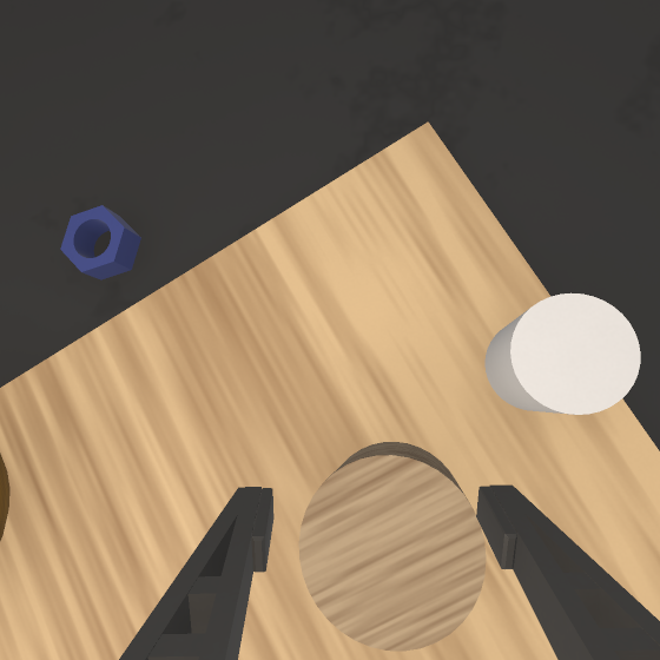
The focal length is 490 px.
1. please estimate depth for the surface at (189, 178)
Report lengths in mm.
162 mm.
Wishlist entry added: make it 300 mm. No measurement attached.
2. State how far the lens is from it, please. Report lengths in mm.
The depth is 162 mm.
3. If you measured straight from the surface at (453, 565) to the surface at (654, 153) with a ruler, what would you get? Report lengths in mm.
Looks like 126 mm.
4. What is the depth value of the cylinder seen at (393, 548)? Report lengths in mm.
The camera is 100 mm from the cylinder seen at (393, 548).
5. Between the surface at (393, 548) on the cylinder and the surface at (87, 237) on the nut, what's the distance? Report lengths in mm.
My estimate is 133 mm.
